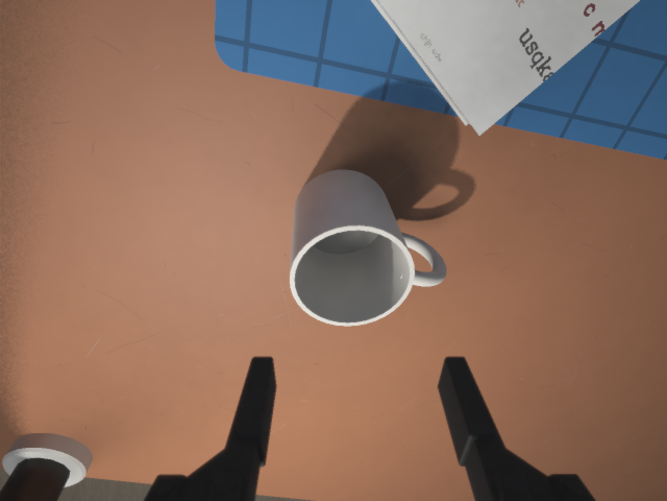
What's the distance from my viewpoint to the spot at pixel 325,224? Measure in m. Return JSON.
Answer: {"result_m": 0.217}
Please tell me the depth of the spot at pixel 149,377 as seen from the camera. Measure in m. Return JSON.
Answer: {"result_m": 0.396}
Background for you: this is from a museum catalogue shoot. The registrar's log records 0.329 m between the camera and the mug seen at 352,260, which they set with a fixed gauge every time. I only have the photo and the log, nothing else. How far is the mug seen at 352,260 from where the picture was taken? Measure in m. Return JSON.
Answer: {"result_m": 0.329}
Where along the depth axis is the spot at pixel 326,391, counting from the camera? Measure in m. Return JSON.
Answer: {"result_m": 0.454}
